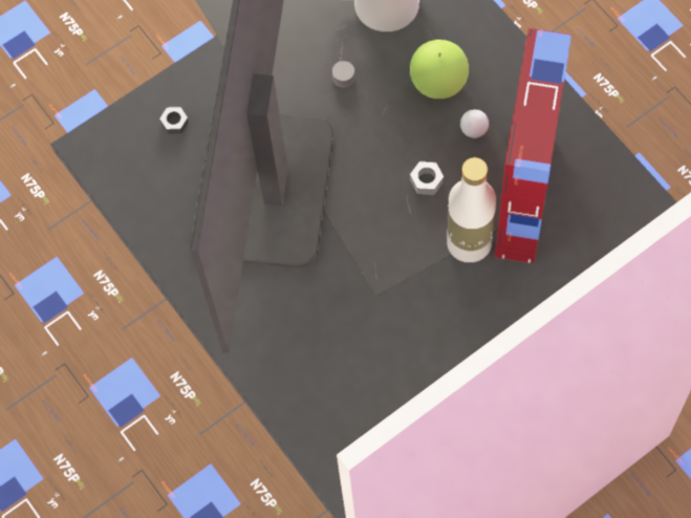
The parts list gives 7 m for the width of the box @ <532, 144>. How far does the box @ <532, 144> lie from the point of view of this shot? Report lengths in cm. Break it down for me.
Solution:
7 m can't be right, so I'll go by the picture.
Physical span ~ 5.2 cm
Edge pixels: (508, 141), (552, 149)
Apparent span = sqrt((552 - 508)**2 + (149 - 141)**2) = 45 px
Focal length ~ 1760 px
Depth = focal length * physical span / apparent span = 1760 * 5.2 / 45 = 203.4 cm
